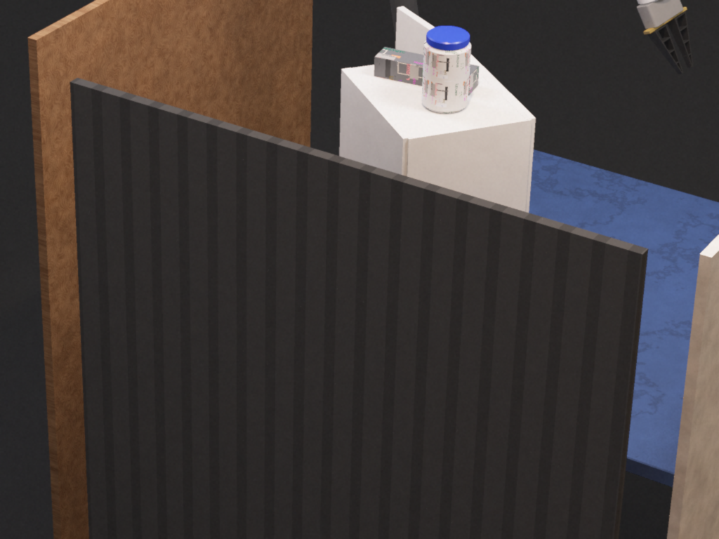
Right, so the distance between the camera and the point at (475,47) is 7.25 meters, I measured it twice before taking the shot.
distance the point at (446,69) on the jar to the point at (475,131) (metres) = 0.12
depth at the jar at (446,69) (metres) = 3.87
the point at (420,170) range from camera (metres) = 3.87
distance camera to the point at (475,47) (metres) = 7.25
